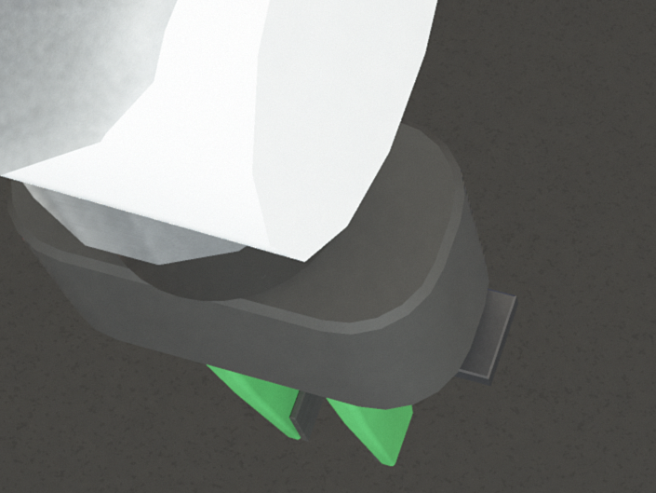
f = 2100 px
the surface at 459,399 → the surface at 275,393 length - 0.272 m
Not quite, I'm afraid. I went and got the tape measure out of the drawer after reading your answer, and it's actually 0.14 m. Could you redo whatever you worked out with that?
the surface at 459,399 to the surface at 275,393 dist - 0.14 m
